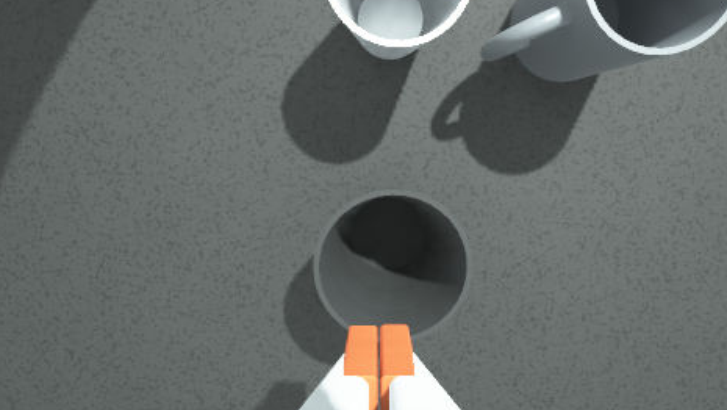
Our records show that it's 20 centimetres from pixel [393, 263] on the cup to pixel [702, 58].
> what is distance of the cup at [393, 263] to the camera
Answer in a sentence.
In camera coordinates, the cup at [393, 263] has a depth of 24.5 centimetres.
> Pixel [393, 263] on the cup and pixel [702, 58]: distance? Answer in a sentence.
In the real scene, pixel [393, 263] on the cup and pixel [702, 58] are separated by 20 centimetres, point to point.
